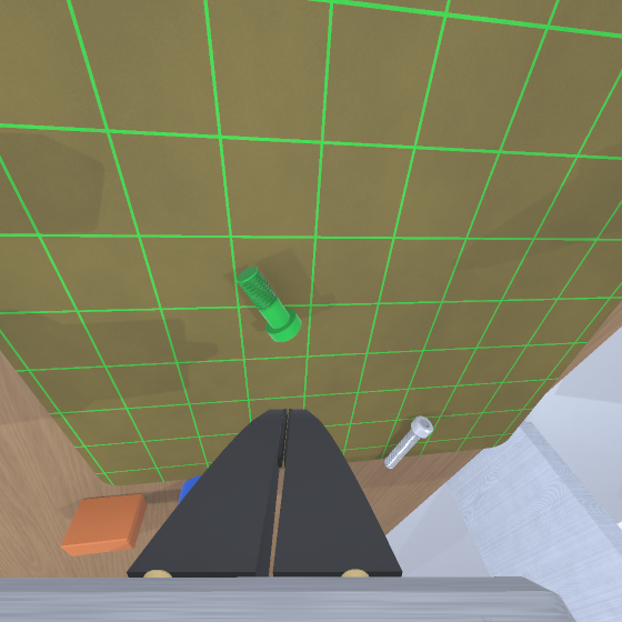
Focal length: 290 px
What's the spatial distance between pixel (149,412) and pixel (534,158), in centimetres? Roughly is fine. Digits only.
26

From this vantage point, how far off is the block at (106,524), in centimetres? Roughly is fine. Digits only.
24

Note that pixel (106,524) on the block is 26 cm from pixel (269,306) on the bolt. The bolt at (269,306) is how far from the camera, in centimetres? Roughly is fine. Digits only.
14

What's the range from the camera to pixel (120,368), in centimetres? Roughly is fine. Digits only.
17

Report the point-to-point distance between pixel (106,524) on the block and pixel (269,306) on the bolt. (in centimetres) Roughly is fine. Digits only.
26

